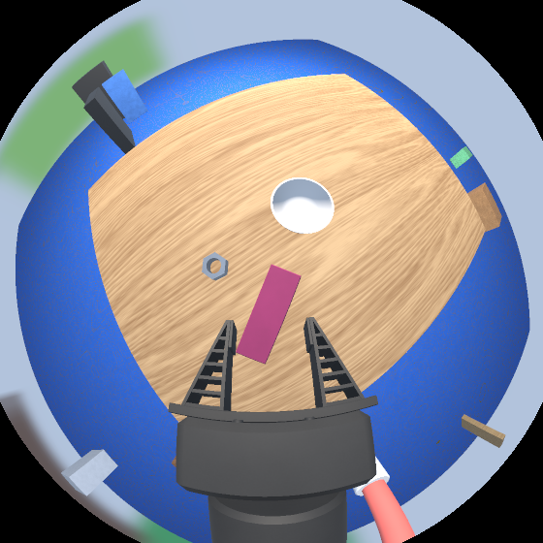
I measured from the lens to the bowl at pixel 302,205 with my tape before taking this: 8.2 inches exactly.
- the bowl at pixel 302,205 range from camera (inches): 8.2
